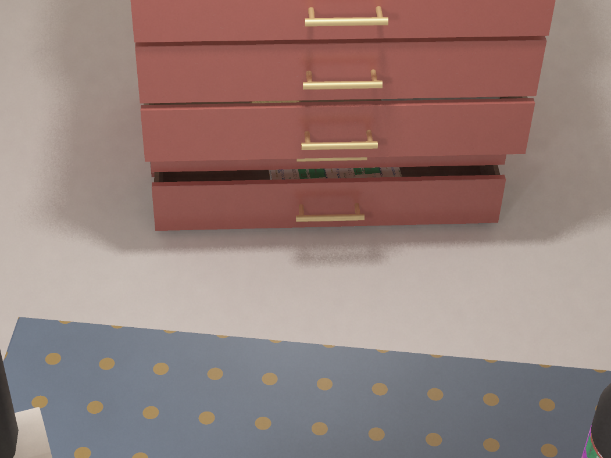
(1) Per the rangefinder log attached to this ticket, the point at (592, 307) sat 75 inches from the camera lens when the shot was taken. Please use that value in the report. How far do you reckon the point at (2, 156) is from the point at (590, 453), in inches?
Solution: 61.4 inches
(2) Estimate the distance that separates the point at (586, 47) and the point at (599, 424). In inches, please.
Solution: It comes to 69.1 inches.
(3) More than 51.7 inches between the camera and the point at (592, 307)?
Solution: yes
